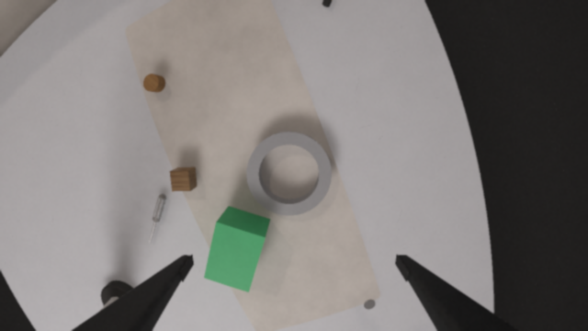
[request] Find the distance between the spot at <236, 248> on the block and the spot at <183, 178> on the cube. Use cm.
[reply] 11.5cm
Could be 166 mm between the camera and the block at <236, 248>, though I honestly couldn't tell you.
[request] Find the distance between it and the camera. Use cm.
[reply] 34.4cm
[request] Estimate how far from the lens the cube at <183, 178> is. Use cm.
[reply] 36.8cm
